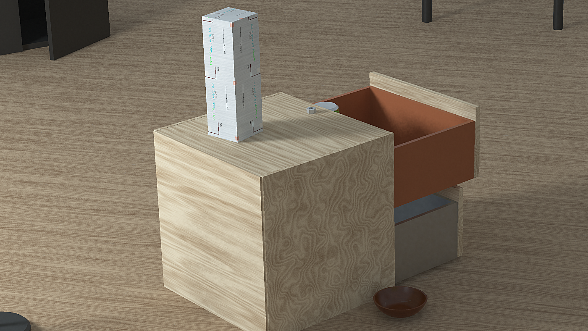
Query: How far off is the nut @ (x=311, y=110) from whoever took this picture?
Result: Approximately 2.94 metres
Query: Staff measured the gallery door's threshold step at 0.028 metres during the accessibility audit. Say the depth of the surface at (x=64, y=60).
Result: Approximately 4.34 metres
